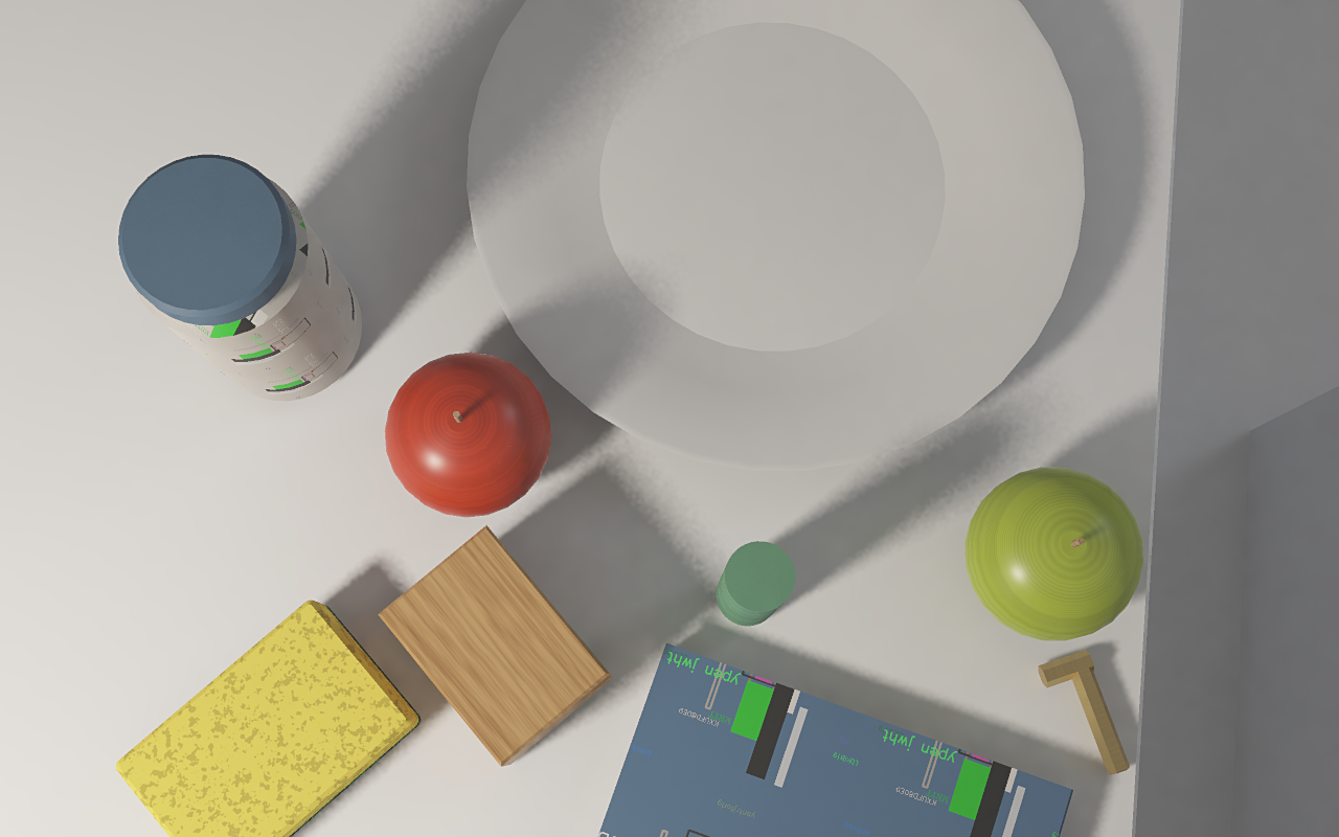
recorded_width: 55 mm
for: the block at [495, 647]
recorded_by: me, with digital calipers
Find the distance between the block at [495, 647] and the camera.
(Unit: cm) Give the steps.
Physical span = 5.5 cm (from the question)
Edge pixels: (441, 692), (550, 602)
Span in pixels = √((550 - 441)² + (692 - 602)²) = 141 px
Focal length ≈ 1570 px
Depth = focal length · physical span / span in pixels = 1570 · 5.5 / 141 = 61.2 cm
